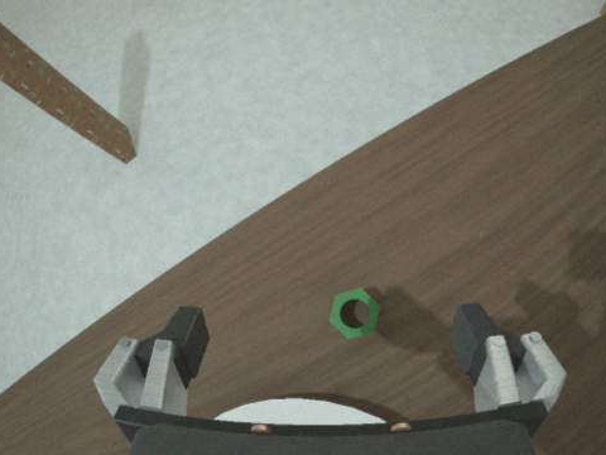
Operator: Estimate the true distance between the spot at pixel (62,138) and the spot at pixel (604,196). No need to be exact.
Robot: Somewhere around 2.29 metres.
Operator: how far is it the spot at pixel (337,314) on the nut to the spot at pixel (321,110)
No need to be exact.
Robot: ~1.26 metres
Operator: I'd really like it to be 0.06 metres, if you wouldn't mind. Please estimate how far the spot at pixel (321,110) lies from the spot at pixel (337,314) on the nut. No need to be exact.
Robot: It's about 1.26 metres.
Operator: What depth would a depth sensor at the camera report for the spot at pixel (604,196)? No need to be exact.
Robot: It's about 0.23 metres away.
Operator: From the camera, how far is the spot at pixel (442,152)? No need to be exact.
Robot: Depth: 0.27 metres.
